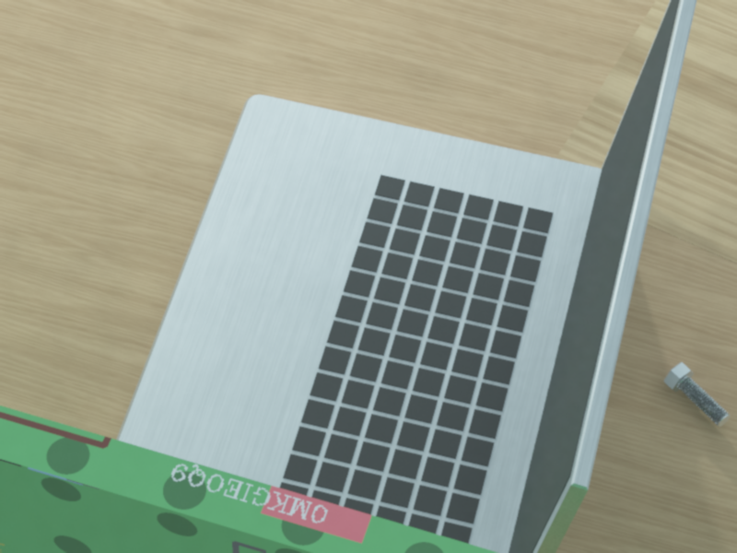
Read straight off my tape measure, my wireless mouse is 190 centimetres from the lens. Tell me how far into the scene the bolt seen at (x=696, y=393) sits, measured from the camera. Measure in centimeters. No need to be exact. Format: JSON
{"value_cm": 118}
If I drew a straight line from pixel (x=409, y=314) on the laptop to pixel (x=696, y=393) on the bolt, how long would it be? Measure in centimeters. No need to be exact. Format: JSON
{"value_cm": 18}
